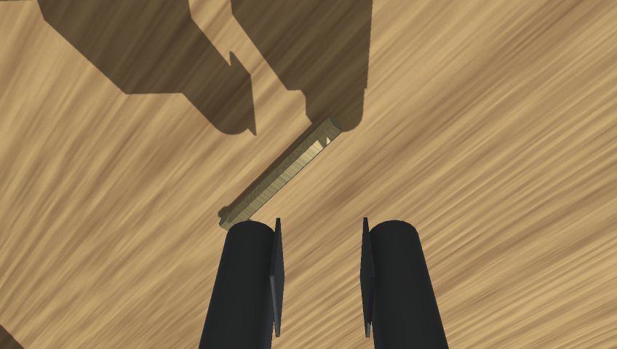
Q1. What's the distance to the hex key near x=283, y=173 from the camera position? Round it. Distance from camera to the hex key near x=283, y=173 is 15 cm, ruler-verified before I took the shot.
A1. Based on your figure, 15 cm.

